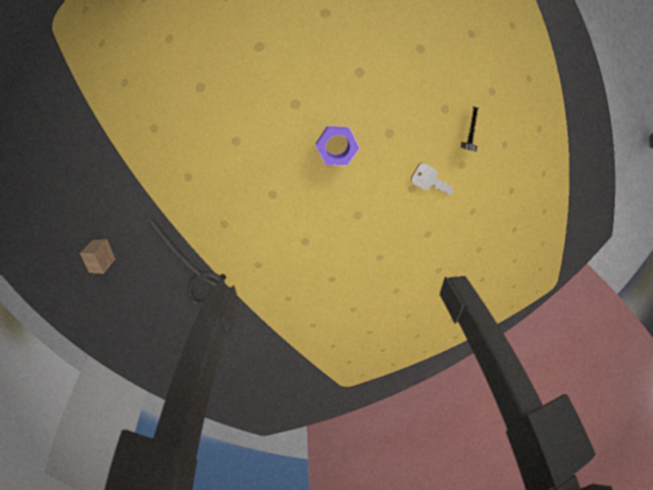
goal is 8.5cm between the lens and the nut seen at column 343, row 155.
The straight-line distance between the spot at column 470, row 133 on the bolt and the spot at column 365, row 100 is 8.6cm.
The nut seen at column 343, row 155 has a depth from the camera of 17.3cm.
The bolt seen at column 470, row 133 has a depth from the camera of 16.6cm.
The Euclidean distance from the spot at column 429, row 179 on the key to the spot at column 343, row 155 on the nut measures 7.4cm.
